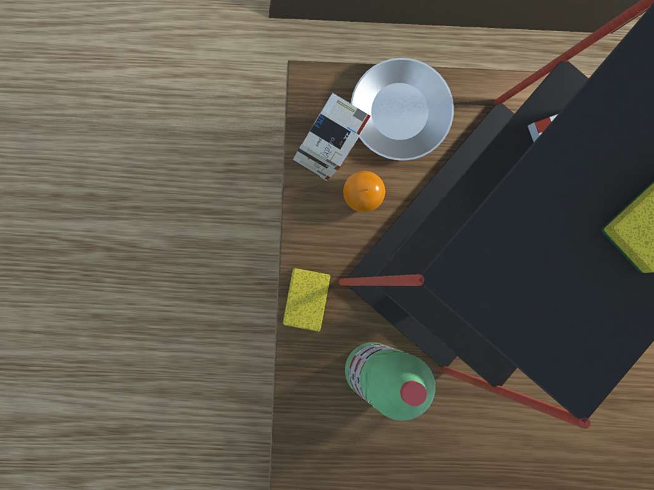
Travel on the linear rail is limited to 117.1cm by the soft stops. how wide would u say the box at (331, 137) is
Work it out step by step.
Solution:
Depth: about 127.2 cm
Edges: (312, 126), (351, 149)
Size in pixels = sqrt((351 - 312)^2 + (149 - 126)^2) = 45 px
Focal length: about 900 px
Real size = depth * size in pixels / focal length = 127.2 * 45 / 900 = 6.4 cm
